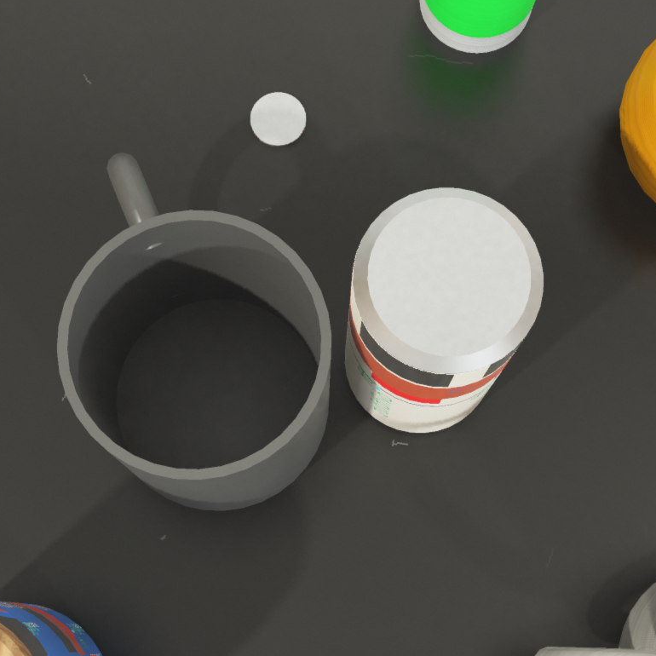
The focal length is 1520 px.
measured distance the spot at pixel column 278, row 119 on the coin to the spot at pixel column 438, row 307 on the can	17.2 cm.
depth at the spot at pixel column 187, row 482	43.7 cm.
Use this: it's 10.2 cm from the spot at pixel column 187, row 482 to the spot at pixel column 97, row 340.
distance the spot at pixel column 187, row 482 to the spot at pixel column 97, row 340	10.2 cm.
